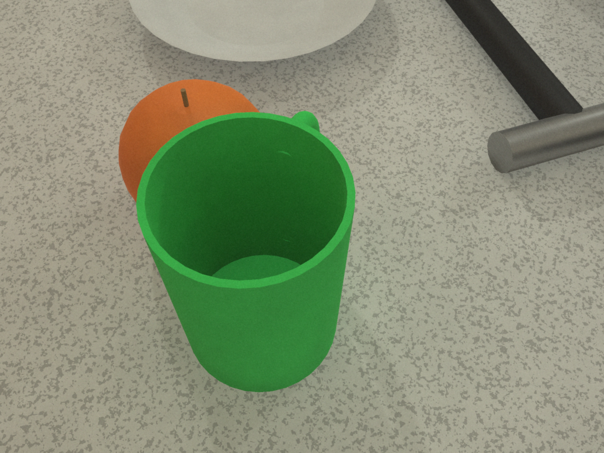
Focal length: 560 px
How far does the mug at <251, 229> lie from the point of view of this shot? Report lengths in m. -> Approx. 0.293 meters.
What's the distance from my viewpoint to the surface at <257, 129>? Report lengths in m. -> Approx. 0.23 meters.
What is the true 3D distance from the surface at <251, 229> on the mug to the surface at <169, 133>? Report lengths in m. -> Approx. 0.064 meters.
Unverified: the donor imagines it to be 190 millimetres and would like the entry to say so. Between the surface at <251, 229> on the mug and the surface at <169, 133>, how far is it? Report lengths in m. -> Approx. 0.064 meters.
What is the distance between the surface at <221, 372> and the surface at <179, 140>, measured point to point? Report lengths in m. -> Approx. 0.113 meters.
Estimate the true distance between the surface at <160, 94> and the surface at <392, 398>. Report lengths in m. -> Approx. 0.194 meters.
